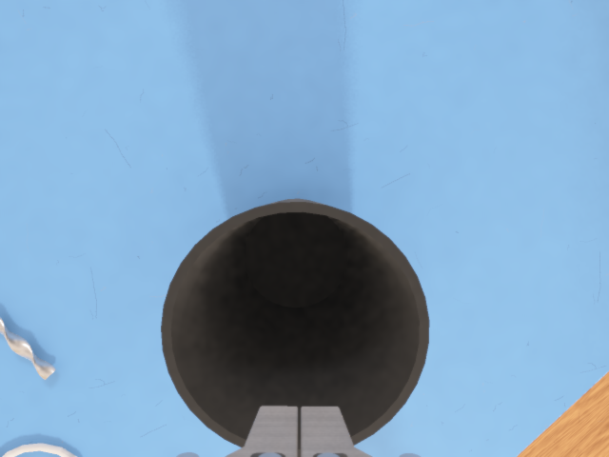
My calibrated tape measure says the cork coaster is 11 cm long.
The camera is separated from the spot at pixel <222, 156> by 27.1 cm.
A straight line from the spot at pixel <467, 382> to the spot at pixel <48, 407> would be 21.4 cm long.
